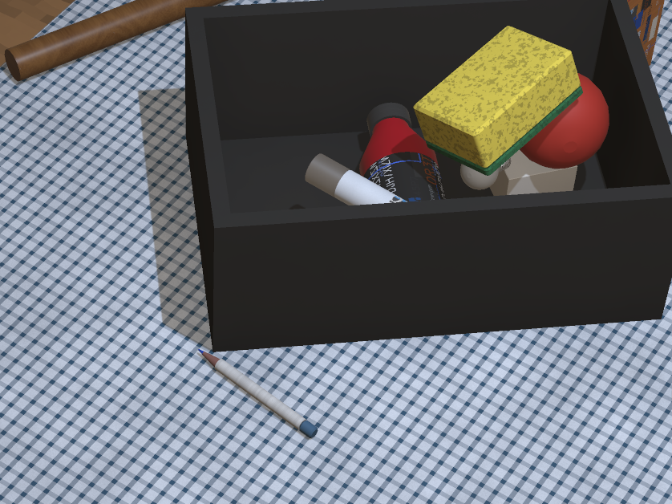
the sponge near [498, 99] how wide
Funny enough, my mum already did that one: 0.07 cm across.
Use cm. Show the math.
0.07 cm can't be right, so I'll go by the picture.
Depth ≈ 139.8 cm
Edges: (466, 61), (532, 137)
Apparent size = √((532 − 466)² + (137 − 61)²) = 101 px
Focal length ≈ 2150 px
Actual size = depth × apparent size / focal length = 139.8 × 101 / 2150 = 6.6 cm
